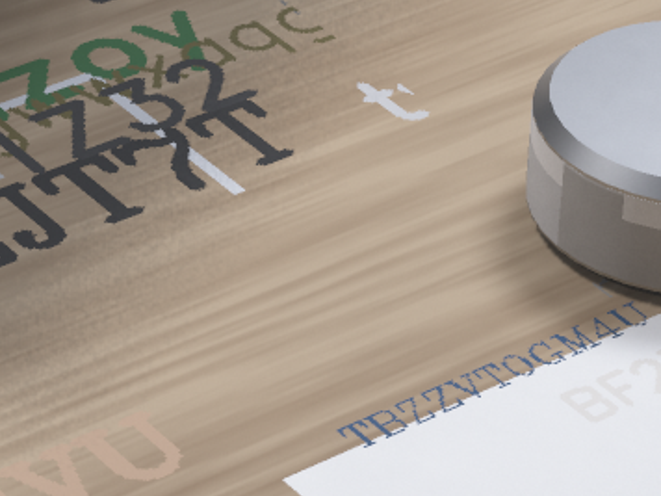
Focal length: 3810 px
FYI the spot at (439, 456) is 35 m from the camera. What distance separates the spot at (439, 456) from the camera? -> That 35 m doesn't fit this picture. I'd estimate 35.1 inches.
